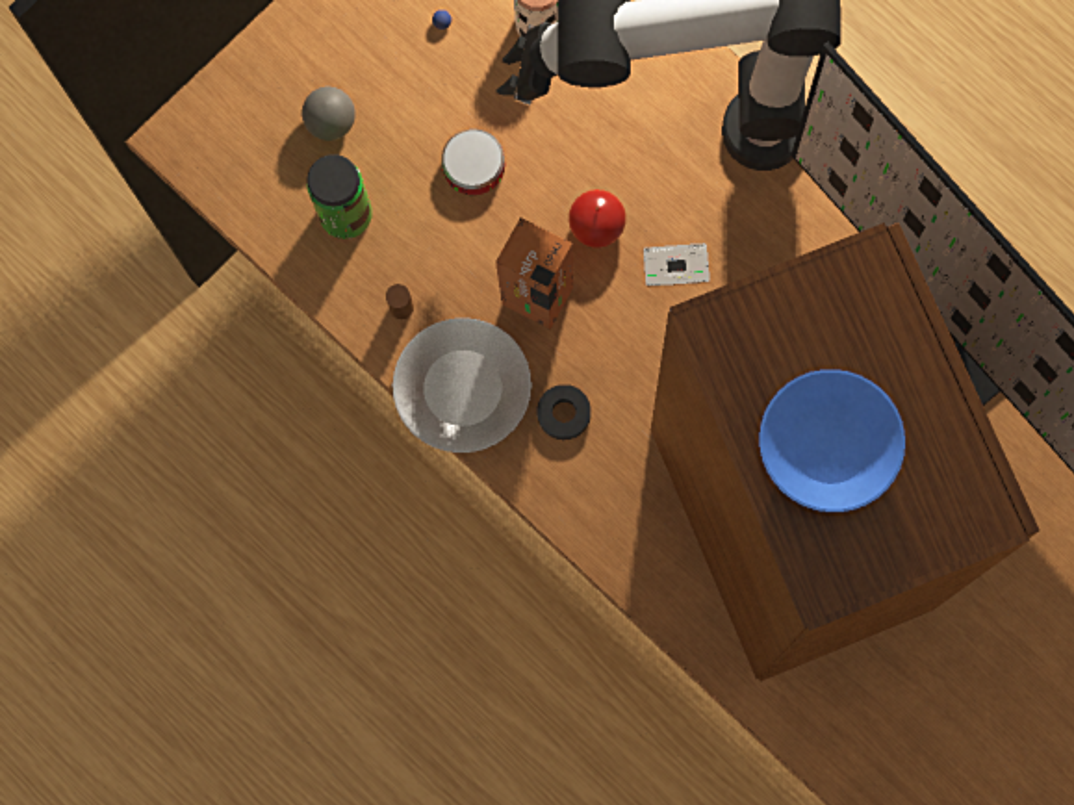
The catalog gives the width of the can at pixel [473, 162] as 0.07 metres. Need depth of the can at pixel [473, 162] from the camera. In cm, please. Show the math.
Real size ≈ 7.0 cm, as given
Endpoints: (442, 162), (503, 162)
Size in pixels = 503 - 442 = 61 px
Focal length ≈ 2040 px
Depth = focal length × real size / size in pixels = 2040 × 7.0 / 61 = 234.1 cm
